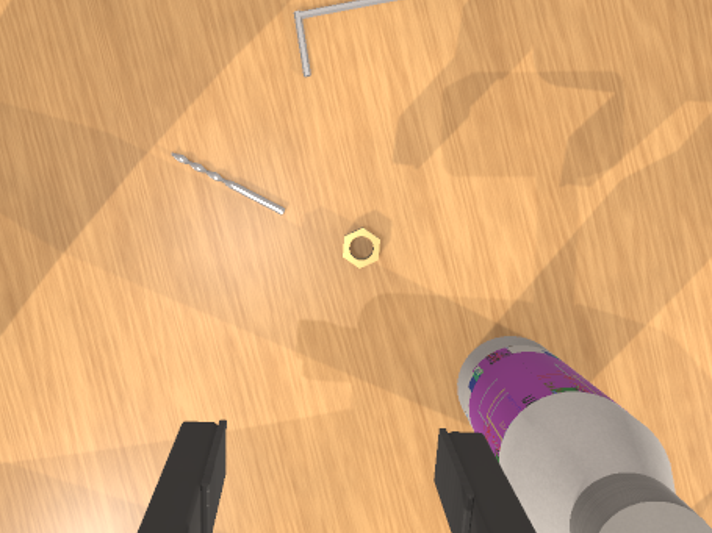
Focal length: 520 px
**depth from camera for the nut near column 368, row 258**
23.4 centimeters

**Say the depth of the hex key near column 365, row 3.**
22.4 centimeters

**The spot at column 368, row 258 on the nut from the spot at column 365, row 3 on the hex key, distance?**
11.5 centimeters

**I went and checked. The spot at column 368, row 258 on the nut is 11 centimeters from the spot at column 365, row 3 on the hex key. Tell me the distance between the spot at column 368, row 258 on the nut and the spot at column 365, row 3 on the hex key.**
11 centimeters

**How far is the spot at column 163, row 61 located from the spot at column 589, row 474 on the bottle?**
22 centimeters

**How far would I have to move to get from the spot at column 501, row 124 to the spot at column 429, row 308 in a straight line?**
8.6 centimeters

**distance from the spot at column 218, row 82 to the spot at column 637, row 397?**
23 centimeters

